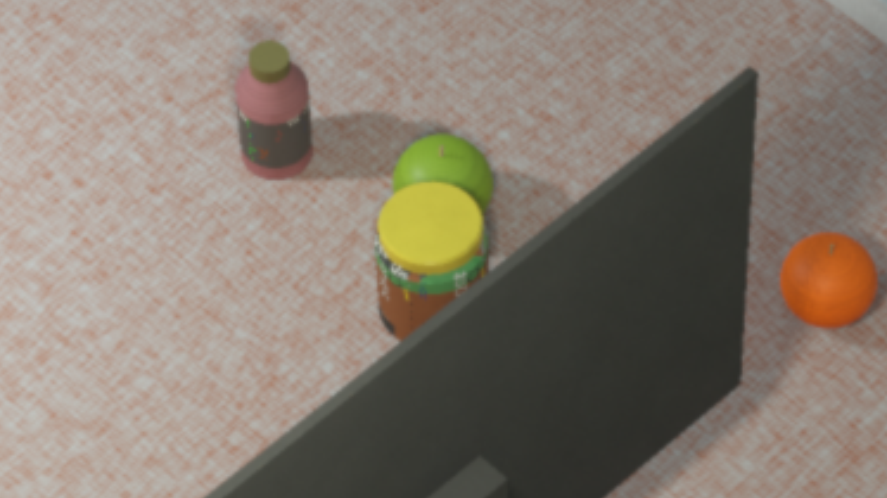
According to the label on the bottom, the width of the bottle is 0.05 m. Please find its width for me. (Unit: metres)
0.05 m.
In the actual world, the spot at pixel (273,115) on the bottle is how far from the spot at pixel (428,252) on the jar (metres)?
Approx. 0.17 m.
